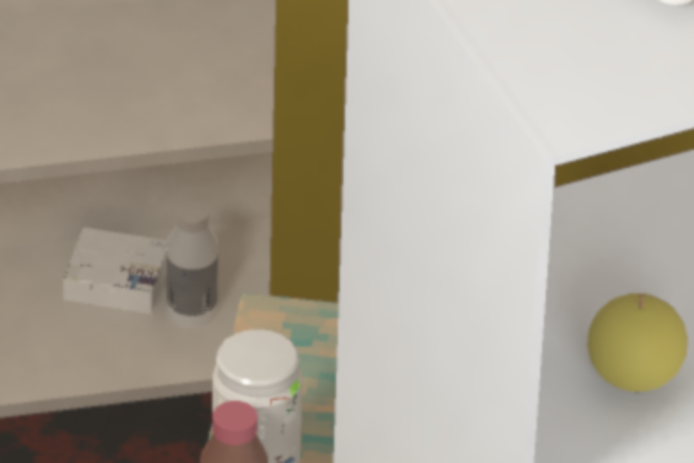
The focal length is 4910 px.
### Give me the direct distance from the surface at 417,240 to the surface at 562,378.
0.4 feet.

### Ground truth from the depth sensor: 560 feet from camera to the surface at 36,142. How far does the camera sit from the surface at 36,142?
It looks closer to 14.4 feet, so I'd double-check that 560 feet.

